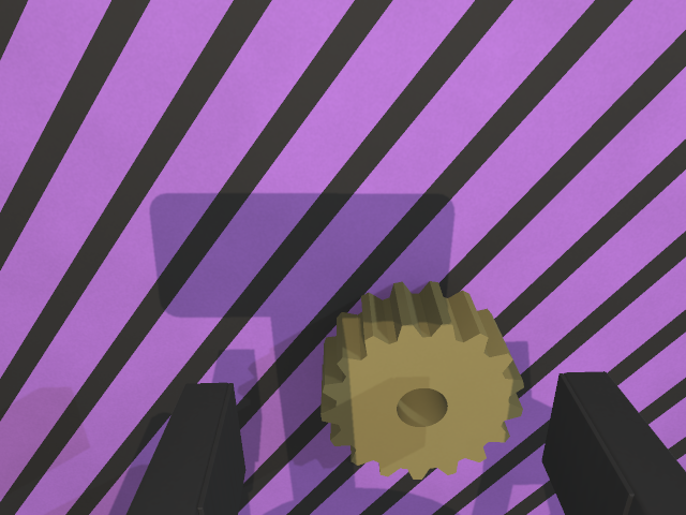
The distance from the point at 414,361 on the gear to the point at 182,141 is 7.3 centimeters.
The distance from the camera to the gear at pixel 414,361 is 12.8 centimeters.
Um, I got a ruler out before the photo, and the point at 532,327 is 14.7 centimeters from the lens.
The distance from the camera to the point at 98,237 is 13.3 centimeters.
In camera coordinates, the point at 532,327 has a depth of 14.7 centimeters.
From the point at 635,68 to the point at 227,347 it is 11.9 centimeters.
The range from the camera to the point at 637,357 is 15.2 centimeters.
